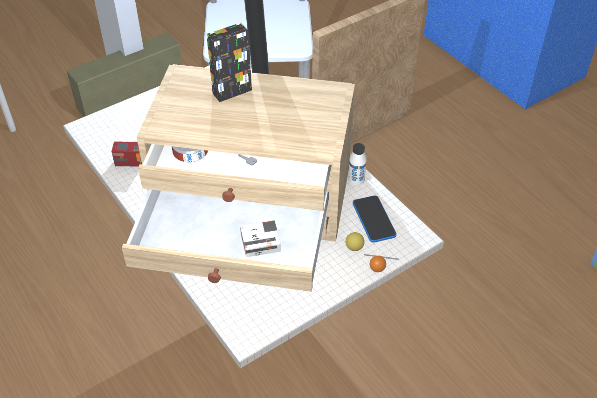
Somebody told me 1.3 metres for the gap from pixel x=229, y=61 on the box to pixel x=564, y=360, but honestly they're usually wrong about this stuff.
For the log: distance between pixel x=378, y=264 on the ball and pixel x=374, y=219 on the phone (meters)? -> It comes to 0.17 metres.
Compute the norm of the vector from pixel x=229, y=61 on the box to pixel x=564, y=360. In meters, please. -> It comes to 1.65 metres.
